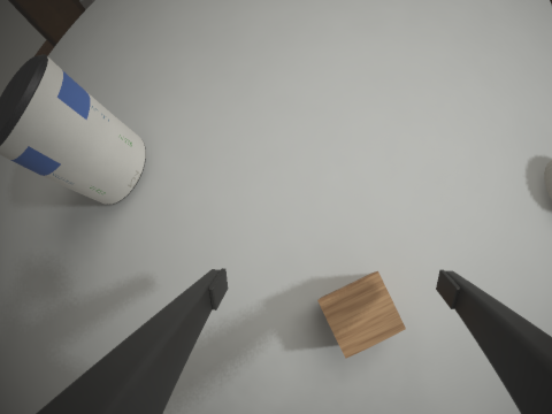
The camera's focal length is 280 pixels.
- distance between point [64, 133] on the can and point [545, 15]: 520 millimeters
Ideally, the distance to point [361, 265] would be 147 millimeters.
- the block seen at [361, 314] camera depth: 123 millimeters
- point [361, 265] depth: 160 millimeters
